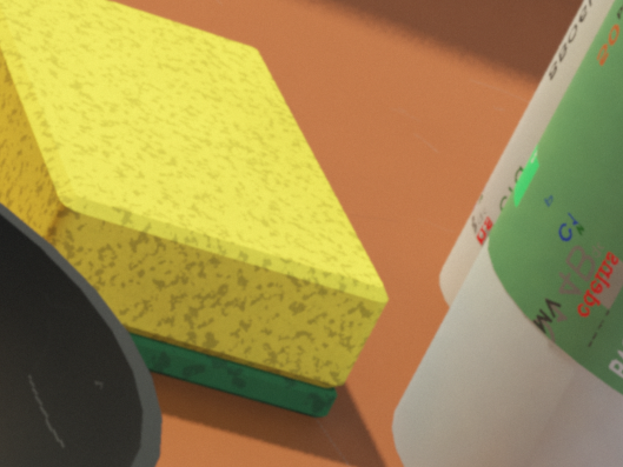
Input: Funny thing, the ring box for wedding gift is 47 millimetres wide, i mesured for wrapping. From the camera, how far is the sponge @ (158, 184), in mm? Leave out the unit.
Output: 592
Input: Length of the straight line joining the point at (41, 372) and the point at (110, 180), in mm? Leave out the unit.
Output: 97
